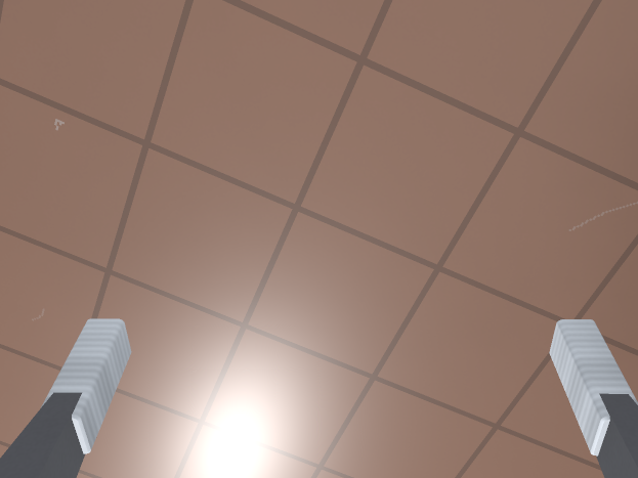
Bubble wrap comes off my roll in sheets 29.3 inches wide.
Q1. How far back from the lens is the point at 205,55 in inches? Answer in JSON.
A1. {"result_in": 6.1}

